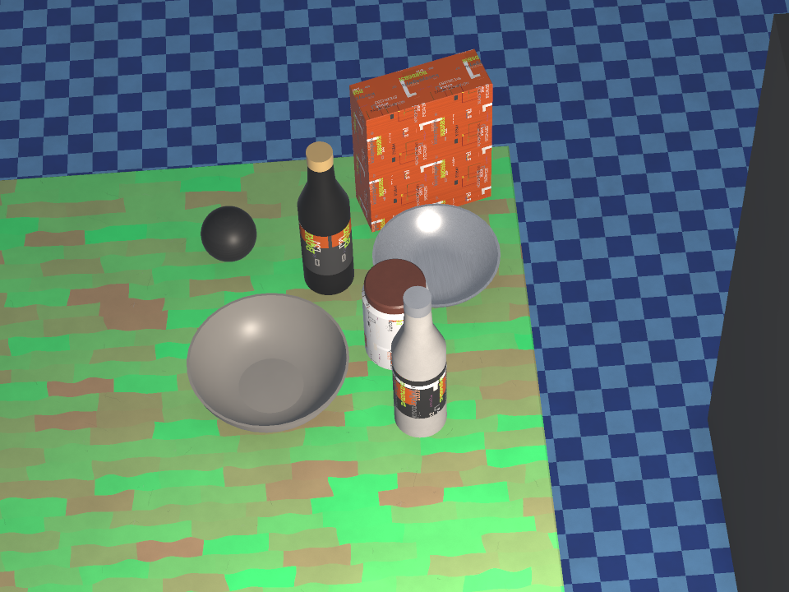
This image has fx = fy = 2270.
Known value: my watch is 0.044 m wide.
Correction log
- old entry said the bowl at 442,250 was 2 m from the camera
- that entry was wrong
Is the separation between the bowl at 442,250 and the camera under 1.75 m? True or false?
False.
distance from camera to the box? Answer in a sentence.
Its depth is about 2.62 m.
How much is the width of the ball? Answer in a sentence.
My estimate is 0.07 m.
